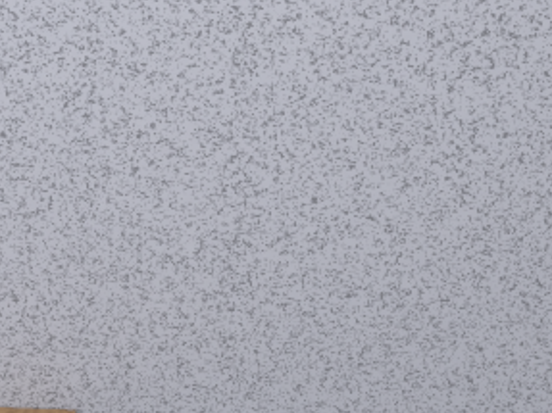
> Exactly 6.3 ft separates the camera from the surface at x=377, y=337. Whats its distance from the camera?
6.3 ft.
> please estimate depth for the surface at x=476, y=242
Around 6 ft.
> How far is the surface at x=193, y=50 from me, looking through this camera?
Around 5.4 ft.
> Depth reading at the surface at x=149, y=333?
Around 6.3 ft.
